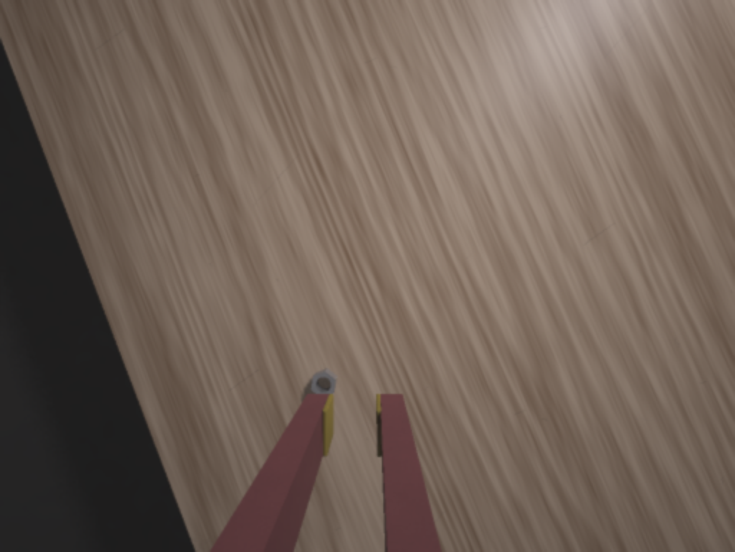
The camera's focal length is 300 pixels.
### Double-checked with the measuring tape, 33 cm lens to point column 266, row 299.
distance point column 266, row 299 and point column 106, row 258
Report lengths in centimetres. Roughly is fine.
19 cm.

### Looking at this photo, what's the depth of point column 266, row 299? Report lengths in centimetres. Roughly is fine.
33 cm.

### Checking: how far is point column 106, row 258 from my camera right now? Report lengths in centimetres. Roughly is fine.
34 cm.

